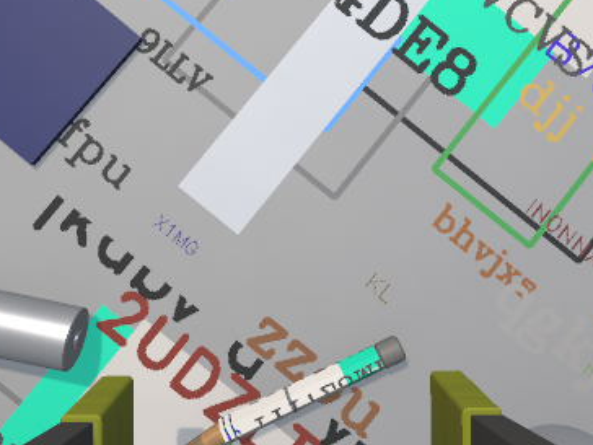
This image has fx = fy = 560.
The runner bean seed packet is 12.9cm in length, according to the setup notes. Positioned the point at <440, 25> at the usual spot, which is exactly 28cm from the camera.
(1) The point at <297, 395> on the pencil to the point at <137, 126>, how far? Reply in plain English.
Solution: As the crow flies, the point at <297, 395> on the pencil to the point at <137, 126> is 15.1cm.
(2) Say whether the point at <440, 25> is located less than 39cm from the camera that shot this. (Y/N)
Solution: Y
